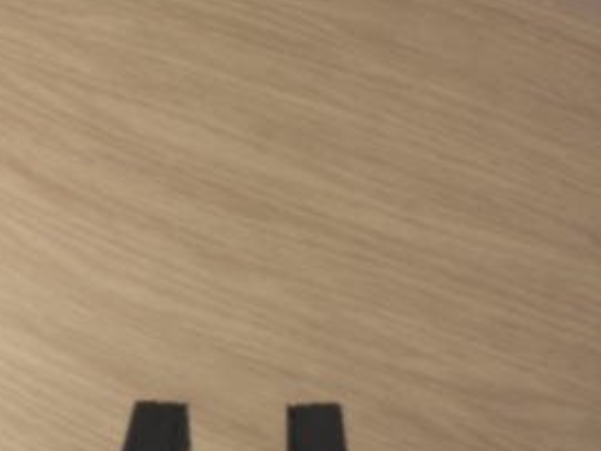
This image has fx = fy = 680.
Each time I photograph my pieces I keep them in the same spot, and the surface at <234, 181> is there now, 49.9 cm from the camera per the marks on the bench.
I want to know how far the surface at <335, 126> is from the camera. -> Roughly 50.5 cm
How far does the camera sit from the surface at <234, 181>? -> 49.9 cm
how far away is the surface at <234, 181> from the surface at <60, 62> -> Roughly 18.2 cm
